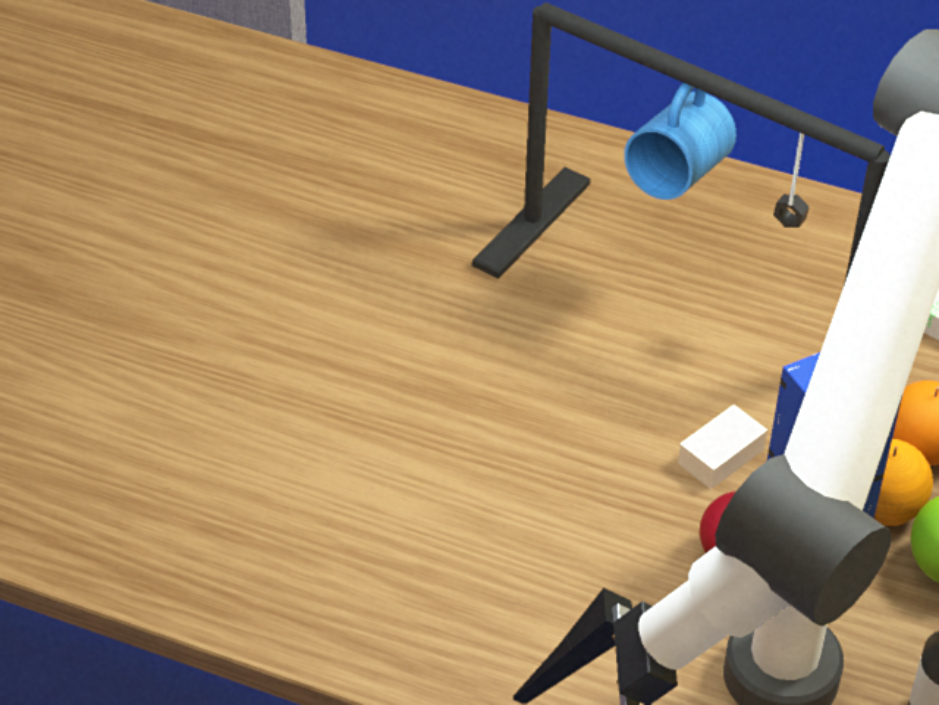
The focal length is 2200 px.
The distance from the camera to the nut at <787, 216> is 6.2 feet.
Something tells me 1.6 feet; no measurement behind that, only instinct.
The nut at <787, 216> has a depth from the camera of 6.2 feet.
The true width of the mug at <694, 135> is 0.2 feet.
